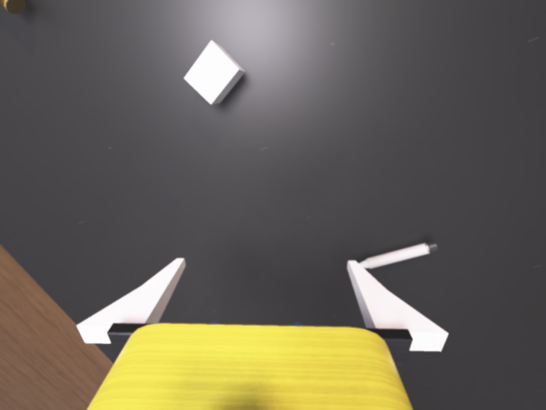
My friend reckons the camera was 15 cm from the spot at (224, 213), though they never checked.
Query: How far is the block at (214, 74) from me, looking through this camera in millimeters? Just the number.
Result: 196
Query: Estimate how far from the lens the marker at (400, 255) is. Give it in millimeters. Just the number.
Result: 273
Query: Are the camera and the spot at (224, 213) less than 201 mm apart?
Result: No.
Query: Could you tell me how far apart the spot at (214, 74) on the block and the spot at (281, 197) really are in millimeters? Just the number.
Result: 128
